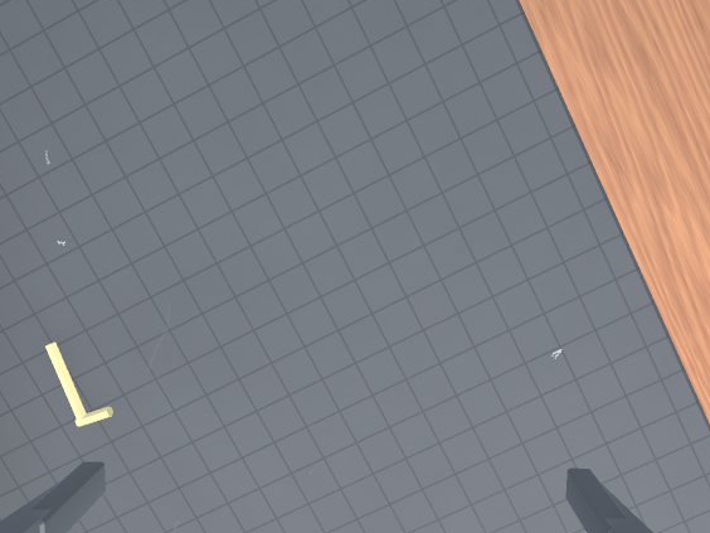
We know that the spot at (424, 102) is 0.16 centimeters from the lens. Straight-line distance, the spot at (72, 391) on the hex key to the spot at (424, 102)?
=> 17.4 centimeters
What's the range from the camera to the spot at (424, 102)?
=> Roughly 19.1 centimeters. The 0.16 centimeters figure must have the wrong number or unit.
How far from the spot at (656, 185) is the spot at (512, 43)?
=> 99.7 centimeters
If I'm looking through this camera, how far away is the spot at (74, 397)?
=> 21.3 centimeters
